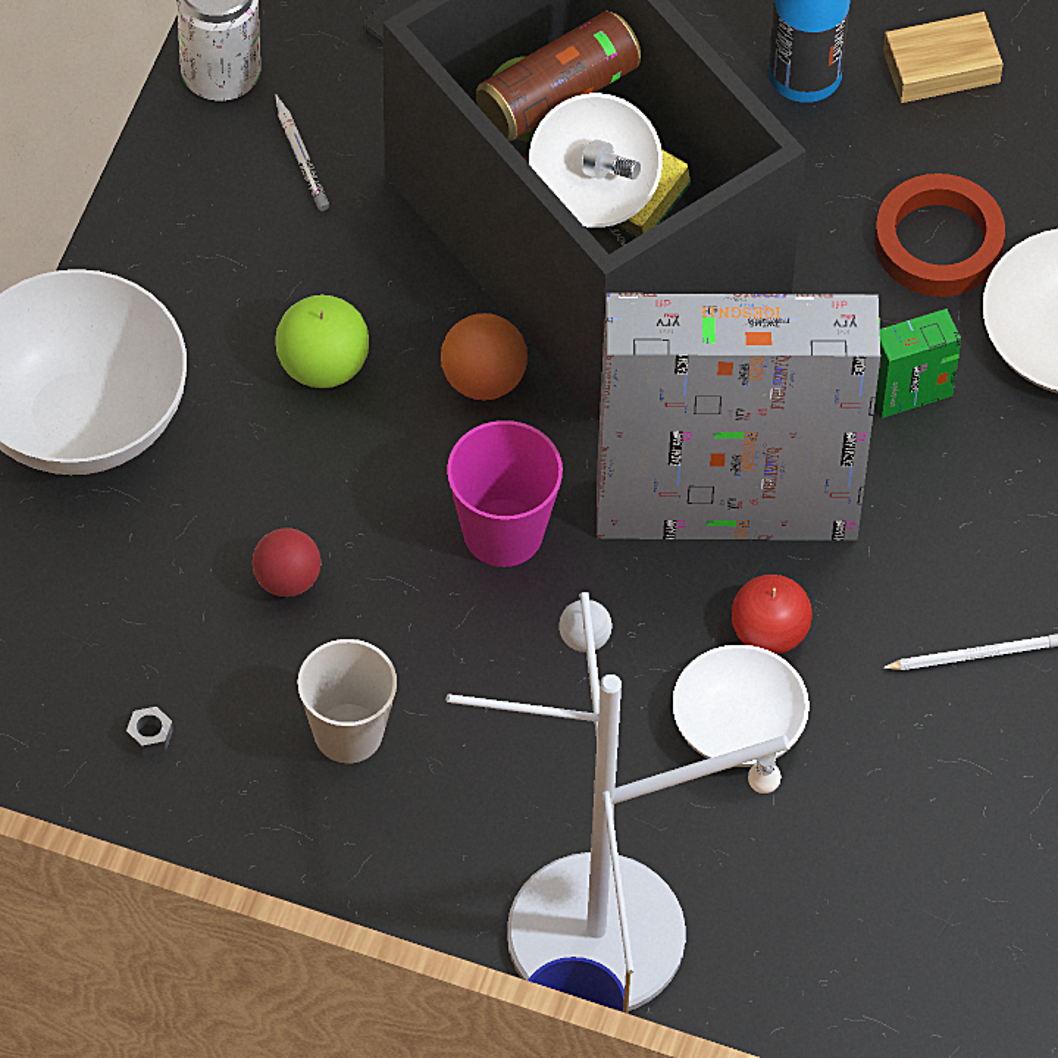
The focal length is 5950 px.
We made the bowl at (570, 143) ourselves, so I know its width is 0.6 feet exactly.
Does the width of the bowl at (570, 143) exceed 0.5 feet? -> Yes
